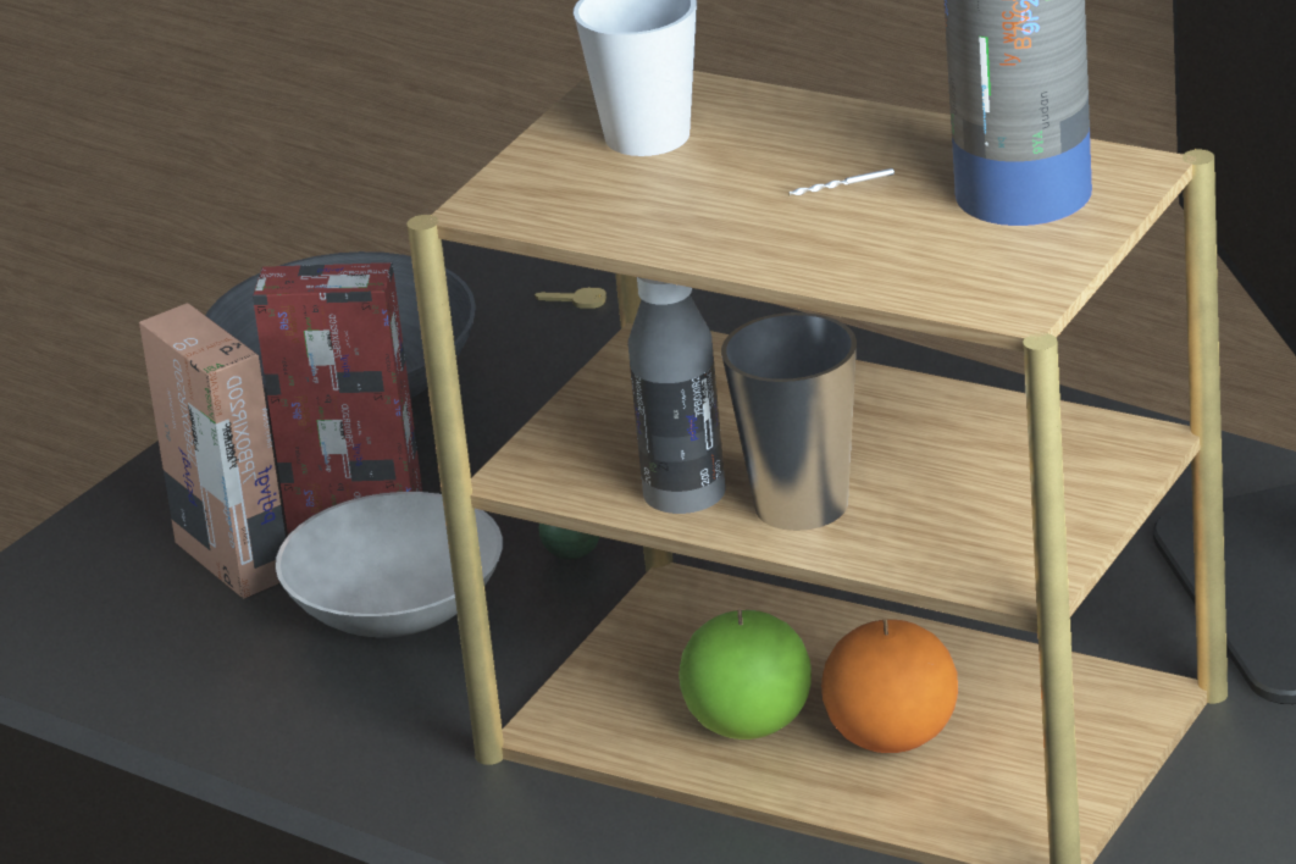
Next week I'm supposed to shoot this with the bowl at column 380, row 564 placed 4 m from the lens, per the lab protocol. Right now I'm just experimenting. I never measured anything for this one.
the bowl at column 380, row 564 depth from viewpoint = 2.94 m
